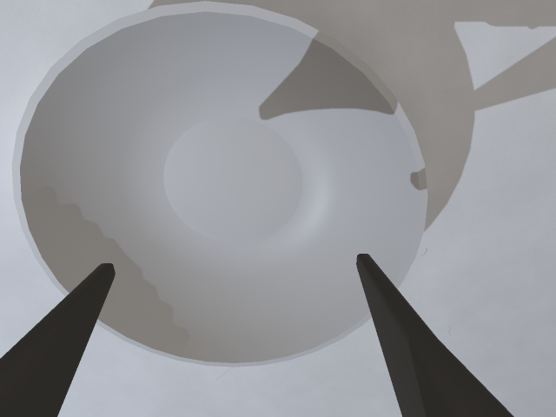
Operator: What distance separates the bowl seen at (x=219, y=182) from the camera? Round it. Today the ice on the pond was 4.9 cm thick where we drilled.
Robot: ~20 cm
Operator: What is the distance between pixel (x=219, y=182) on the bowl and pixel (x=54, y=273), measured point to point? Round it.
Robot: ~9 cm
